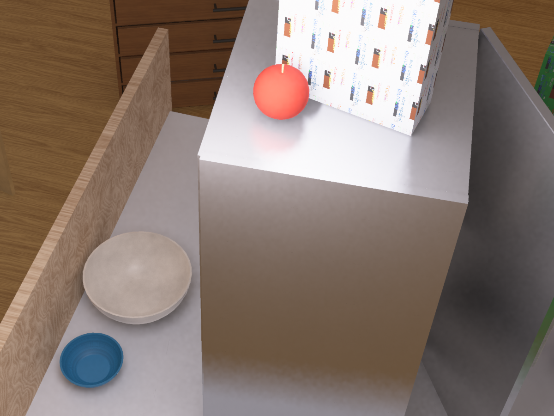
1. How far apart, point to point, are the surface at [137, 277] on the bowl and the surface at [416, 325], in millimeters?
About 671 mm apart.
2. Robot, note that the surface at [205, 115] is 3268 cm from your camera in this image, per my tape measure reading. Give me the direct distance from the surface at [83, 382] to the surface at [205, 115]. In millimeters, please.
The distance is about 1842 mm.
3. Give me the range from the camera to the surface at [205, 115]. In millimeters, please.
I think there's been a mix-up: it looks like 3268 mm, not 3268 cm.
